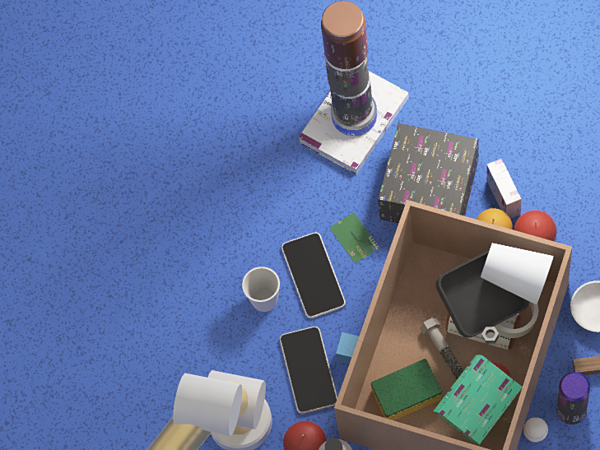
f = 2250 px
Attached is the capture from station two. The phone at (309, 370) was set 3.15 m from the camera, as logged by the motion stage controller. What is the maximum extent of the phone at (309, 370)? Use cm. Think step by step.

Depth ≈ 315.0 cm, as given
Opposite edges: (298, 331), (318, 410)
Span in pixels = √((318 - 298)² + (410 - 331)²) = 81 px
True span = depth × span in pixels / focal length = 315.0 × 81 / 2250 = 11.3 cm
